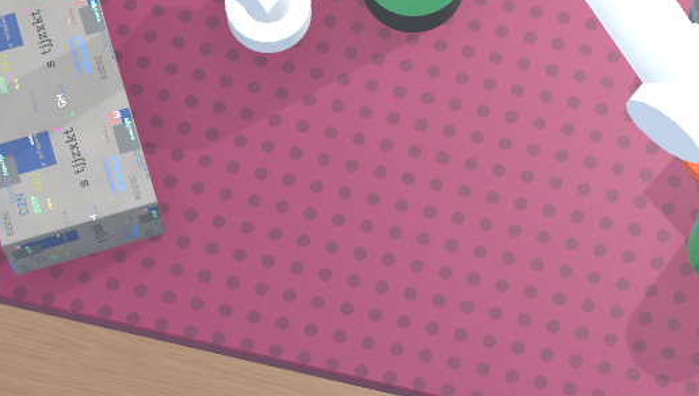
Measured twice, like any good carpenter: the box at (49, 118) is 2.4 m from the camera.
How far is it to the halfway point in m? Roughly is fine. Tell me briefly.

It works out to 1.2 m.

